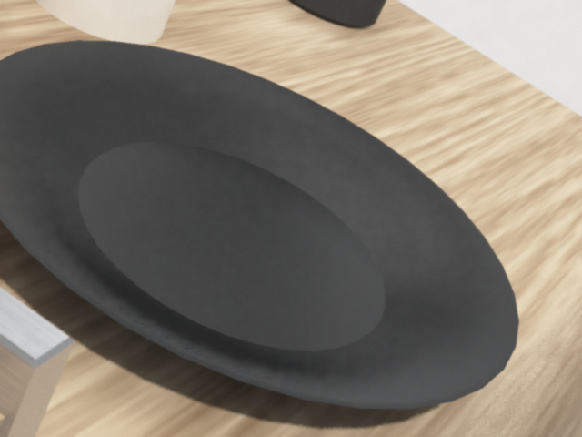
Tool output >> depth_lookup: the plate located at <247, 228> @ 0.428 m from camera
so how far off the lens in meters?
0.428 m
